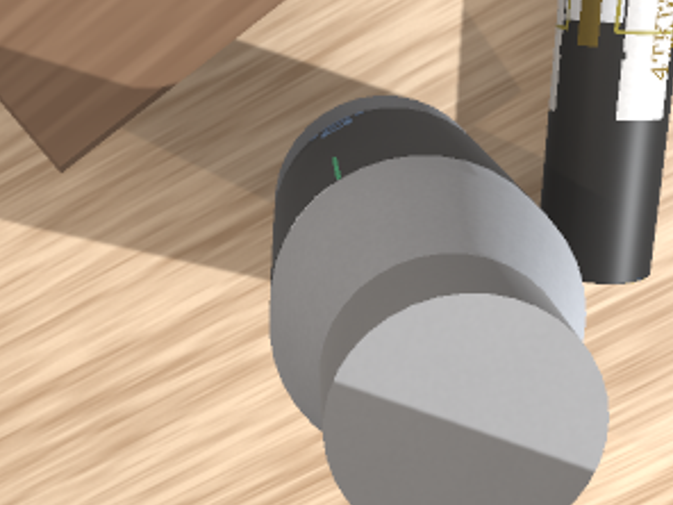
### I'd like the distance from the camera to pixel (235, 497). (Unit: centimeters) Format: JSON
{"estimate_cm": 20.8}

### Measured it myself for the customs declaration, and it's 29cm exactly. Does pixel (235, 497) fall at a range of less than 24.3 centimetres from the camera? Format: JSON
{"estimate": false}

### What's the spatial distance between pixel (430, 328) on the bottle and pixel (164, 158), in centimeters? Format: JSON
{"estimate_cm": 13.9}

